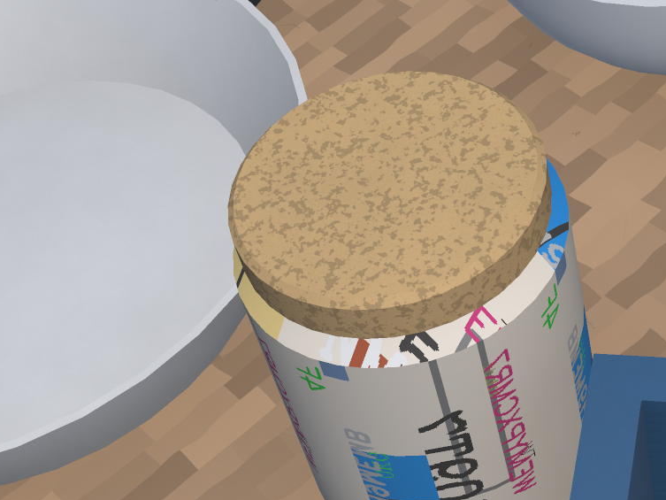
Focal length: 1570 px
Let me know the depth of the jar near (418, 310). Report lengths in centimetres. 36.7 cm
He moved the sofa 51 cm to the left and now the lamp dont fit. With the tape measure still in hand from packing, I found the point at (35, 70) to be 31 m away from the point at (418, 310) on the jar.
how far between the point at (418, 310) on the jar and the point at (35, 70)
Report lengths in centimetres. I think there's been a mix-up: it looks like 30.7 cm, not 31 m.
